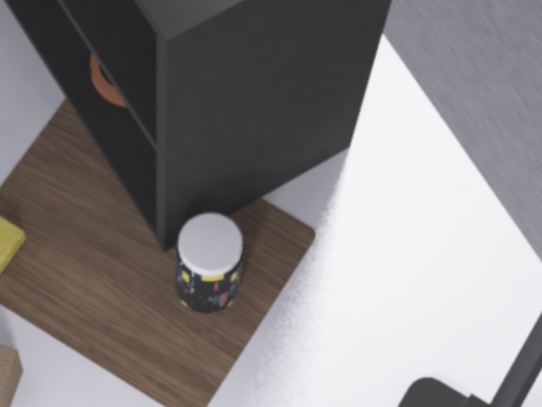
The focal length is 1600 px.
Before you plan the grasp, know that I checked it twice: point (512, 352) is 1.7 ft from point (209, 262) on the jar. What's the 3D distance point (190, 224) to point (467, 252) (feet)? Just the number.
1.6
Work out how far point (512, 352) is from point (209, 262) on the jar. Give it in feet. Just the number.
1.7
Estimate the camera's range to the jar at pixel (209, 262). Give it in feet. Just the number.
7.5
